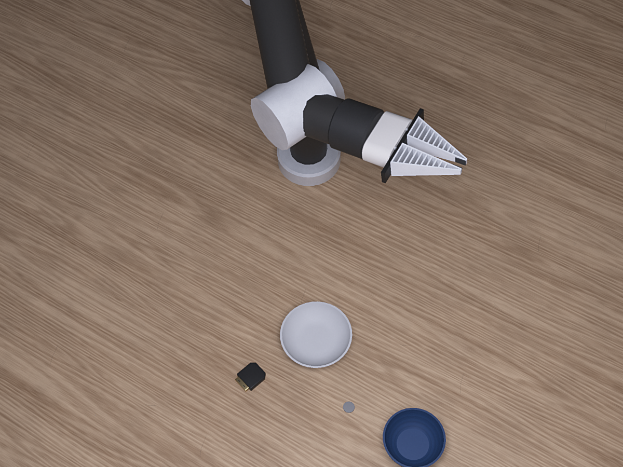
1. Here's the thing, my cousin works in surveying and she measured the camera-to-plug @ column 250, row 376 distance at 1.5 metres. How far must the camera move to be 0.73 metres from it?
Going by the figure you gave, it's 0.77 metres.
